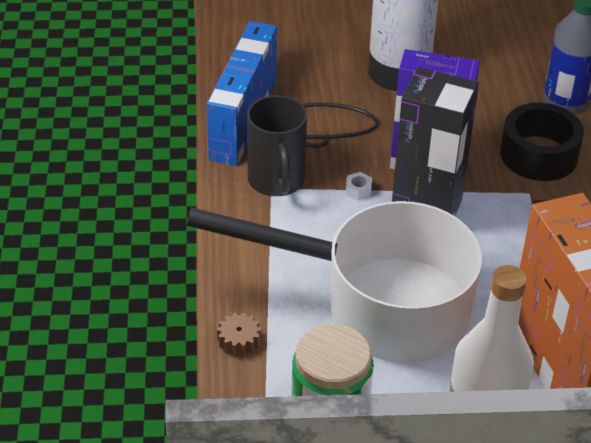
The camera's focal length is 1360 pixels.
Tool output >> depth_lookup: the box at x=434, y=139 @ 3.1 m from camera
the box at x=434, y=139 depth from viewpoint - 3.1 m
